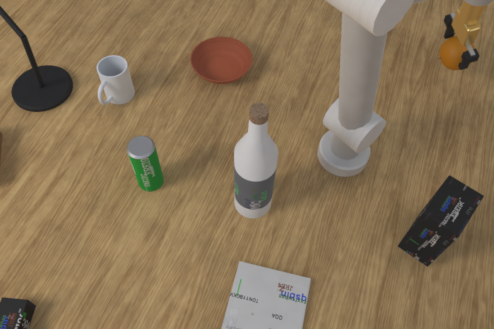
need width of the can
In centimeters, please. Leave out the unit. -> 5.1
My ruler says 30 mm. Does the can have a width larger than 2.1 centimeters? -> Yes
